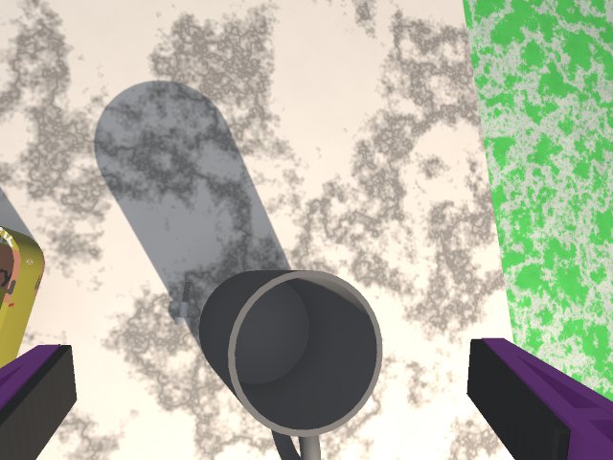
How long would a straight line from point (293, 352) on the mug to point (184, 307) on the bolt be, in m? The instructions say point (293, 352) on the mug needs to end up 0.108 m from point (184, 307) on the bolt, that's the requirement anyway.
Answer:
about 0.077 m
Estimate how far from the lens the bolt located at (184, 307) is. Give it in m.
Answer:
about 0.303 m
